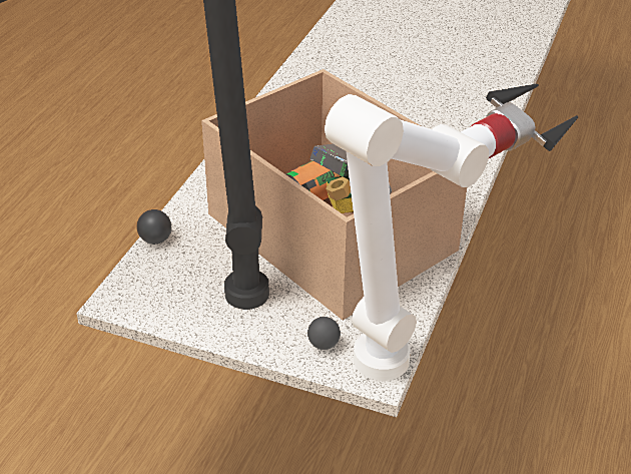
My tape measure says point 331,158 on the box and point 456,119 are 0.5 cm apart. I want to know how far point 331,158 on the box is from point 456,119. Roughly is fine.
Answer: That 0.5 cm doesn't fit this picture. I'd estimate 0.5 meters.
